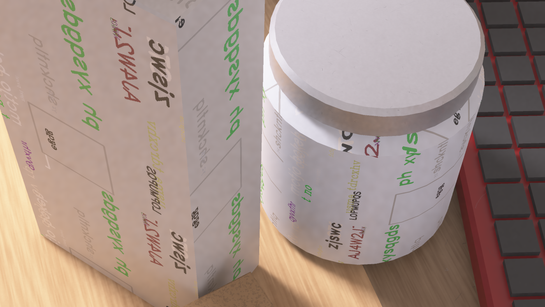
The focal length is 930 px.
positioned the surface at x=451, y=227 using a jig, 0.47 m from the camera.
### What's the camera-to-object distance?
0.47 m

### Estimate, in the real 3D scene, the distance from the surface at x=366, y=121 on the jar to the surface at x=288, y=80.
around 0.037 m

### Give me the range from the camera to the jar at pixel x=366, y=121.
around 0.367 m

